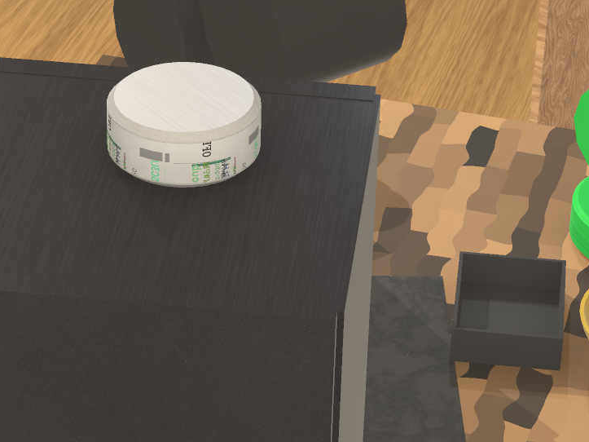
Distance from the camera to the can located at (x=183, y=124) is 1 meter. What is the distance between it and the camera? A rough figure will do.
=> 1 meter
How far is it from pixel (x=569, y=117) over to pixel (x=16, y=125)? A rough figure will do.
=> 1.2 meters
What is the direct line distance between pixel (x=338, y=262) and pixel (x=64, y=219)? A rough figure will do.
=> 0.1 meters
